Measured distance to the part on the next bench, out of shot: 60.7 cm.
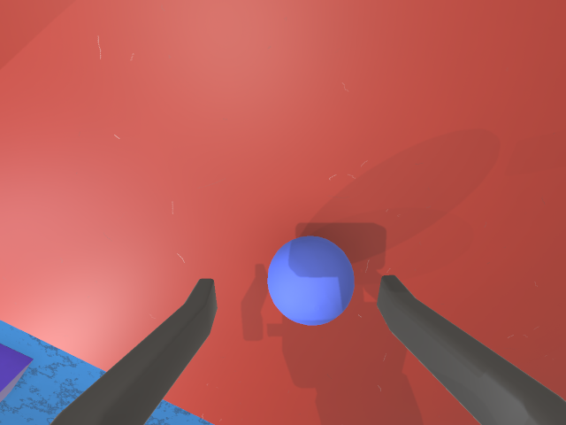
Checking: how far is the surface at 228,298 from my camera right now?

24.3 cm

